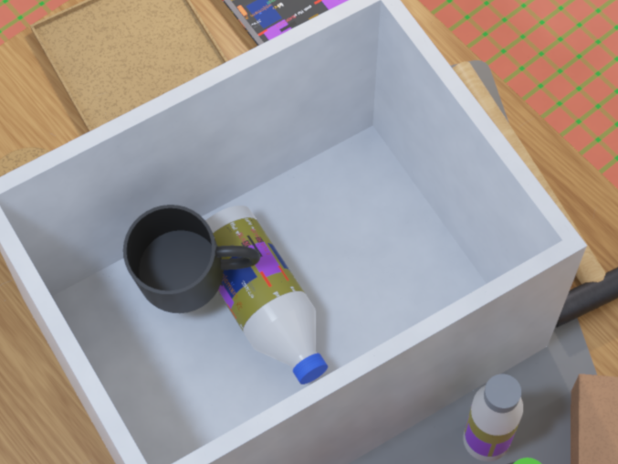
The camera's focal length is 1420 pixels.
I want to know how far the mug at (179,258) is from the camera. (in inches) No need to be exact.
51 inches.
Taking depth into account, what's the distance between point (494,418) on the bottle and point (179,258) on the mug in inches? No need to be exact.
13 inches.
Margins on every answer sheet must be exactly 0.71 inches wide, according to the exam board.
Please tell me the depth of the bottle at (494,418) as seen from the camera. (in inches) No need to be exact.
47 inches.
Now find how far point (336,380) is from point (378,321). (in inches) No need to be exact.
10 inches.
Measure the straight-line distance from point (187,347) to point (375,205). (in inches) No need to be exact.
9 inches.
